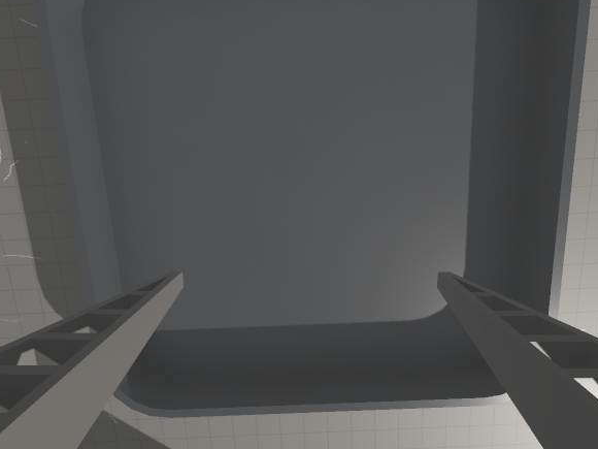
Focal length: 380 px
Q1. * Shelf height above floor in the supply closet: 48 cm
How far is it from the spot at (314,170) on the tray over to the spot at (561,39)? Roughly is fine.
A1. 17 cm.

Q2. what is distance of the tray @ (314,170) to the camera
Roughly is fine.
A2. 26 cm.

